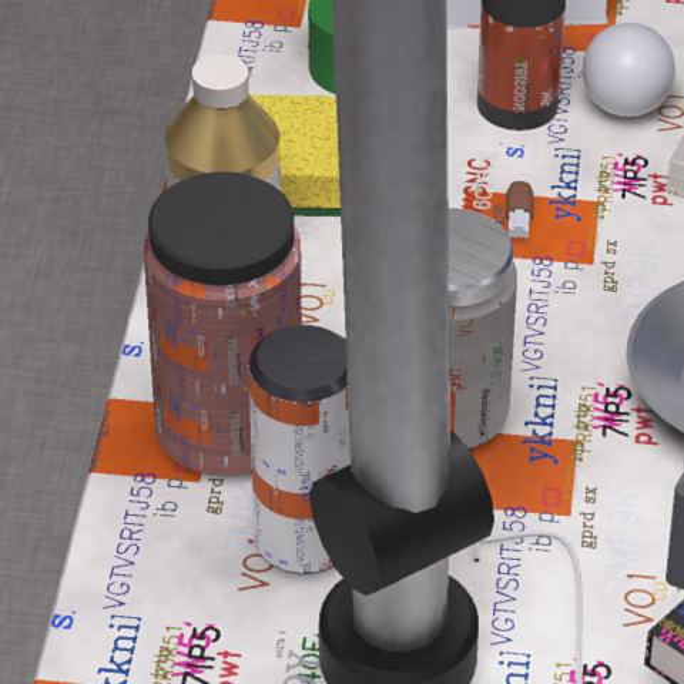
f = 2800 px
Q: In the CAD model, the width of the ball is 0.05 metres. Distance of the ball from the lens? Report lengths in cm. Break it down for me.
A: Physical size = 5.0 cm (your figure)
Edges: (583, 69), (674, 69)
Apparent size = 674 - 583 = 91 px
Depth = focal length · physical size / apparent size = 2800 · 5.0 / 91 = 153.8 cm
